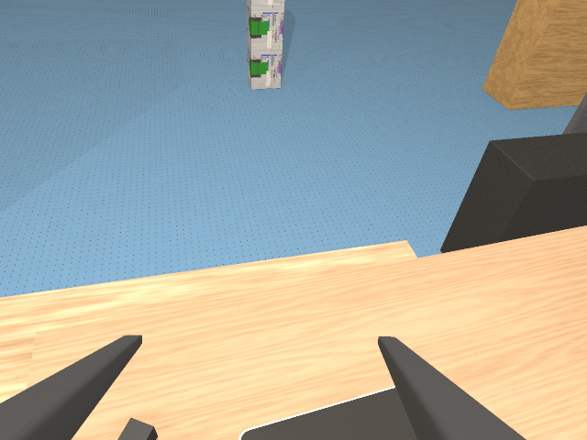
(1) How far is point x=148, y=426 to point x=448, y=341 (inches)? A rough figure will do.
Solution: 10
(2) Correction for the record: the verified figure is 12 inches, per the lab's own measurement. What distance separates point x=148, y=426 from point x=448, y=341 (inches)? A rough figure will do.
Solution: 12
